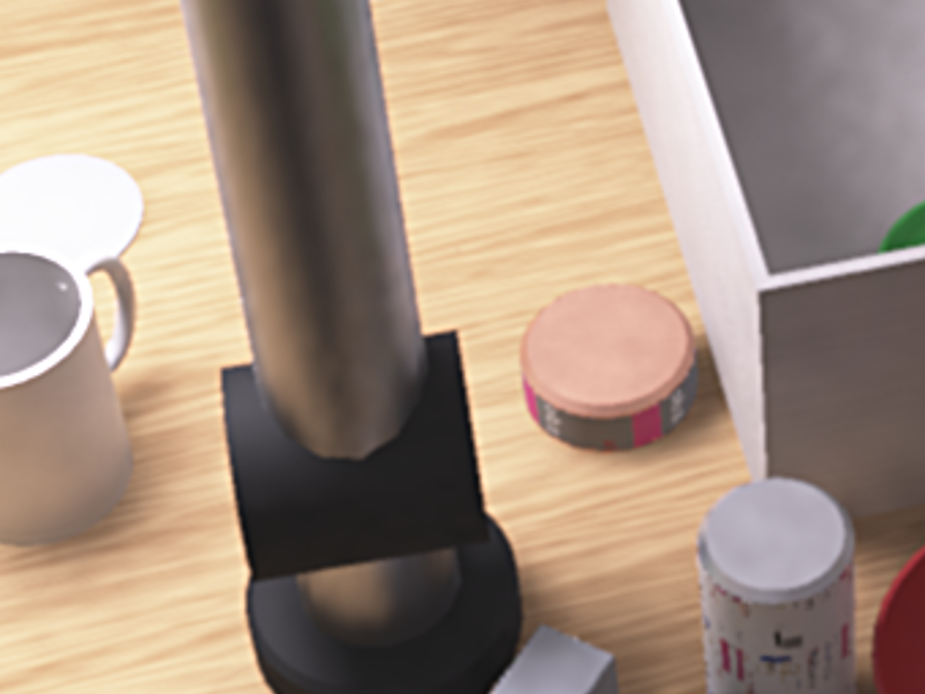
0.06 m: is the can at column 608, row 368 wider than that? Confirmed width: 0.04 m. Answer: no
